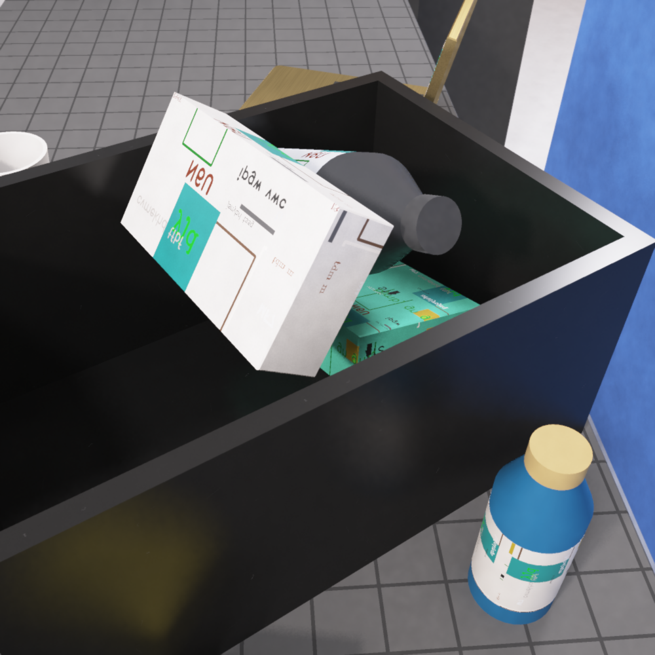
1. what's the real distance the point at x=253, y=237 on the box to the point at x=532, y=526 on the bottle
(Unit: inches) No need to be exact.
8
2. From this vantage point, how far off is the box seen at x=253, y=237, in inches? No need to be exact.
15
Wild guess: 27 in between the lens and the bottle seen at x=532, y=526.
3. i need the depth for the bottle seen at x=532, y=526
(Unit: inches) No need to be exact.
15
